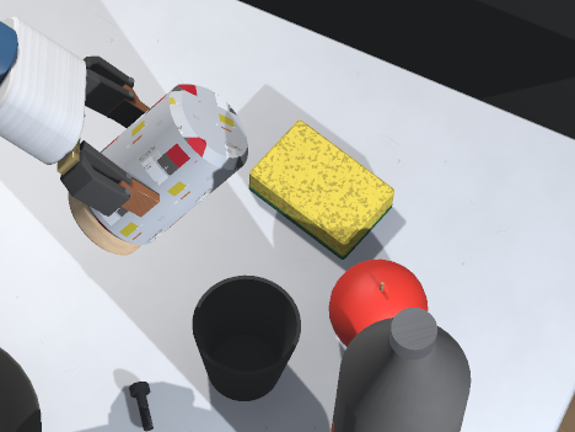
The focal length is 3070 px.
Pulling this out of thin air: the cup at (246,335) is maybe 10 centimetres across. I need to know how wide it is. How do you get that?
Distance ≈ 223.6 cm
Endpoints: (194, 312), (288, 358)
Size in pixels = √((288 - 194)² + (358 - 312)²) = 105 px
Actual size = distance · size in pixels / focal length = 223.6 · 105 / 3070 = 7.6 cm
